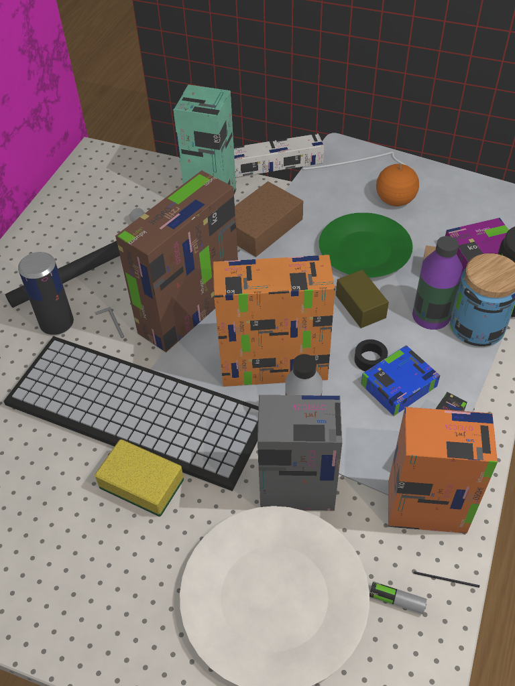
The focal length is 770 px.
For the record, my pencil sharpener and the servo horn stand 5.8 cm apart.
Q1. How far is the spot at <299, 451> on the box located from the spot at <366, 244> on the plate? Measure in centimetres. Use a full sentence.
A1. The 3D distance between the spot at <299, 451> on the box and the spot at <366, 244> on the plate comes to 52.2 cm.

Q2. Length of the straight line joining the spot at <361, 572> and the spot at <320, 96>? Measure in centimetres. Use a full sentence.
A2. Between the spot at <361, 572> and the spot at <320, 96>, the distance is 103.9 cm.

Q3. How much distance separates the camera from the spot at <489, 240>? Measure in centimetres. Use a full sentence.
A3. The spot at <489, 240> has a depth from the camera of 123.7 cm.

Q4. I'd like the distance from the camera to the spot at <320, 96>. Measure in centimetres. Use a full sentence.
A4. The spot at <320, 96> has a depth from the camera of 160.1 cm.

